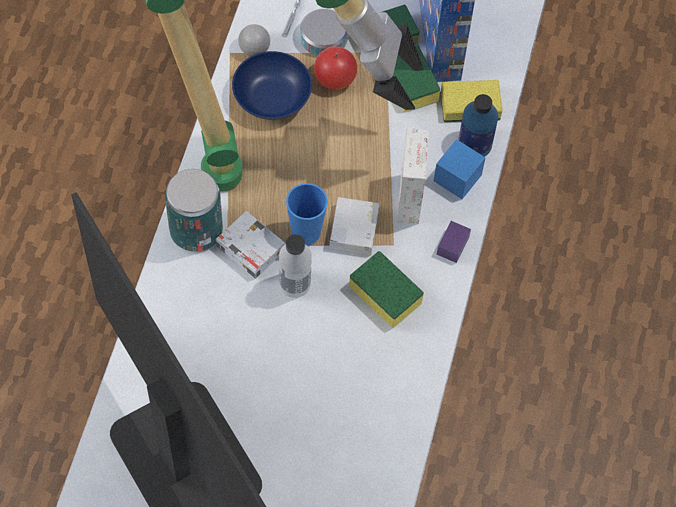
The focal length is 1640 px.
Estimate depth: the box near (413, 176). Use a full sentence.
The z-distance from the camera to the box near (413, 176) is 2.63 m.

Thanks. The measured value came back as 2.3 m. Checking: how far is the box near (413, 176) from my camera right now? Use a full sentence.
The z-distance from the camera to the box near (413, 176) is 2.3 m.

